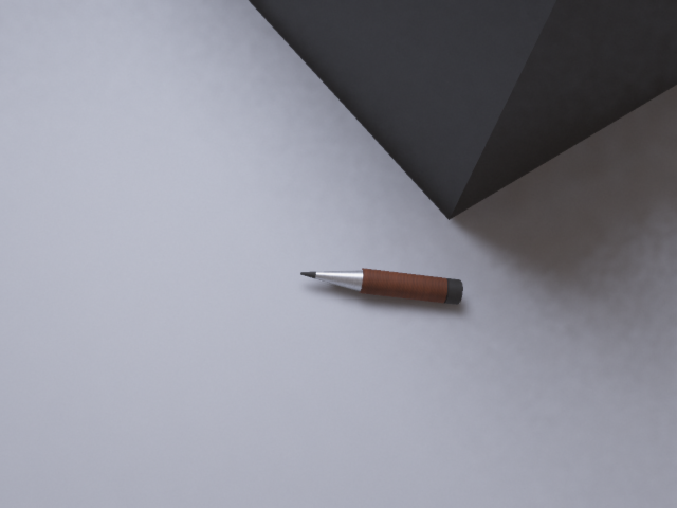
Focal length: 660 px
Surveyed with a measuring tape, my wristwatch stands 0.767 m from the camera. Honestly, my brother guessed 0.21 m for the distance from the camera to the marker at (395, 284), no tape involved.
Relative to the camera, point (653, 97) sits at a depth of 0.557 m.
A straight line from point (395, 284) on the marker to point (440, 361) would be 0.055 m long.
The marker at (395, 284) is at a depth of 0.413 m.
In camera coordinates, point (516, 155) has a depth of 0.447 m.
